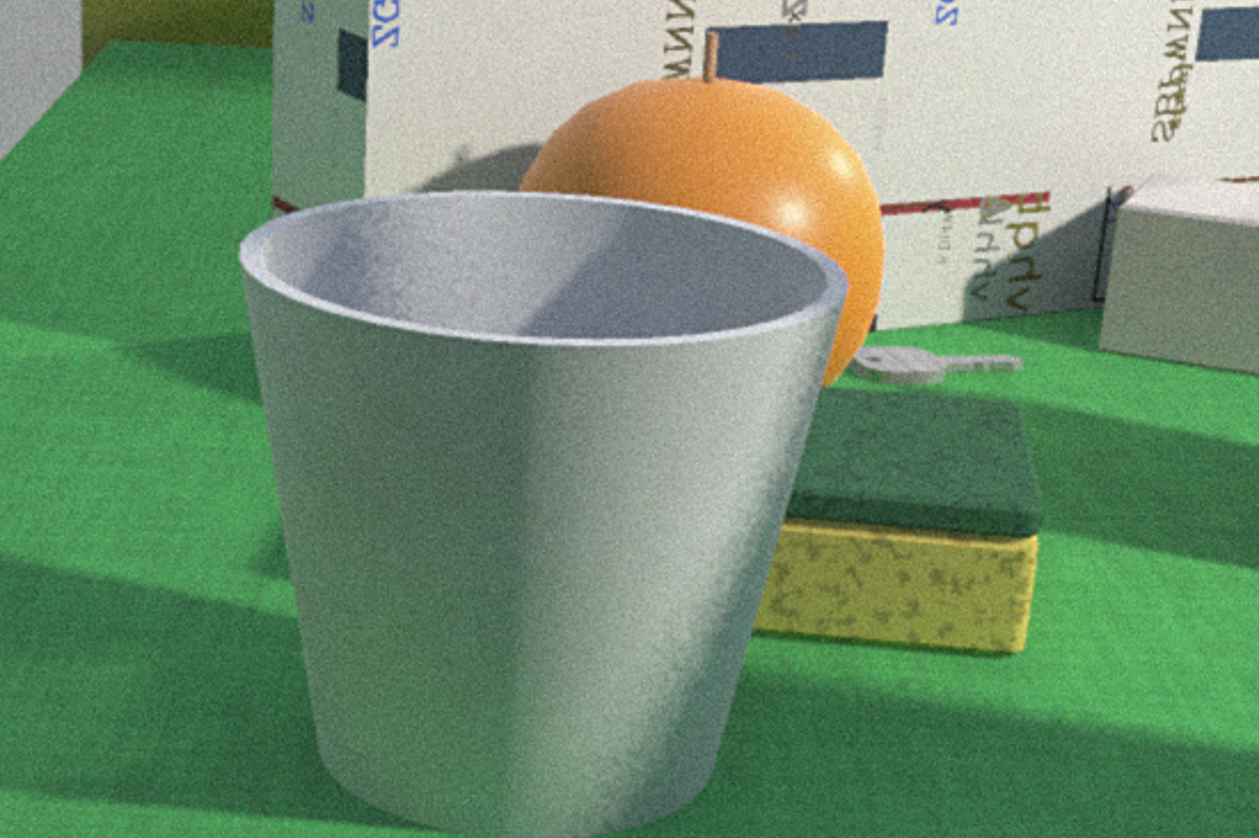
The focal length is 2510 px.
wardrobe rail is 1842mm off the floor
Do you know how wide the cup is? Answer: 72mm
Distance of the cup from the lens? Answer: 338mm
